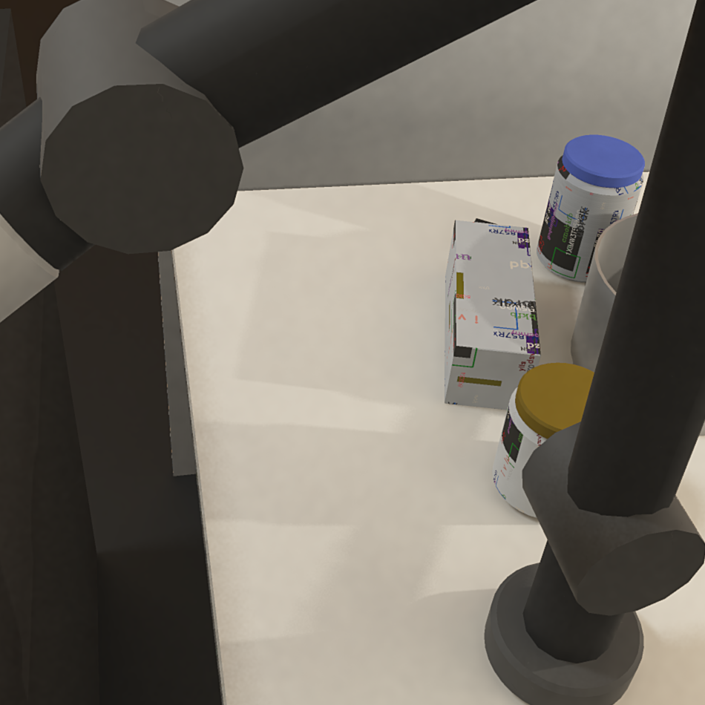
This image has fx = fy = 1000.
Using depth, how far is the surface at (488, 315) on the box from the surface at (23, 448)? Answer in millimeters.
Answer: 420
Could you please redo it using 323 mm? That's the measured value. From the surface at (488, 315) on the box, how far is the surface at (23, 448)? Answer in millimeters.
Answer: 323
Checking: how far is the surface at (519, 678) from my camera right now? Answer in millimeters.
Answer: 536
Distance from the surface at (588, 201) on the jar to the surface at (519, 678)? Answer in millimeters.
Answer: 389
